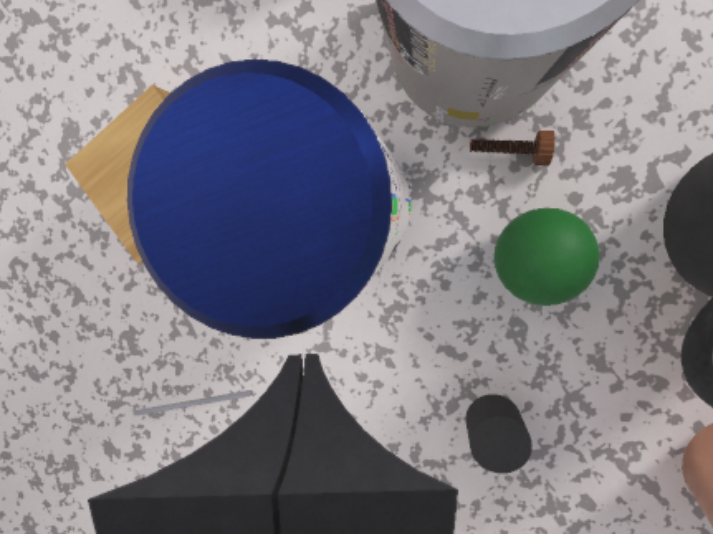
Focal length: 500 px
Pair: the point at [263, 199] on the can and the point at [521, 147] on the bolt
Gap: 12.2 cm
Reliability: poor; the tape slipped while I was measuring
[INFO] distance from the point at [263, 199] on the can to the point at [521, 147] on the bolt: 13.8 cm
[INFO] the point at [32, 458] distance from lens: 27.7 cm
